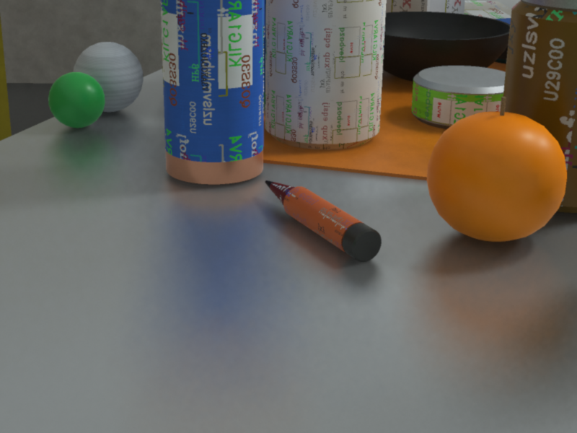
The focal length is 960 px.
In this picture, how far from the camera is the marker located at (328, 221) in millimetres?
It's roughly 532 millimeters from the lens.
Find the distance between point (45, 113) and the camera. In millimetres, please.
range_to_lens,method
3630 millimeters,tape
That's 3630 millimeters.
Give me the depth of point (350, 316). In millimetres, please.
459 millimeters from the camera.
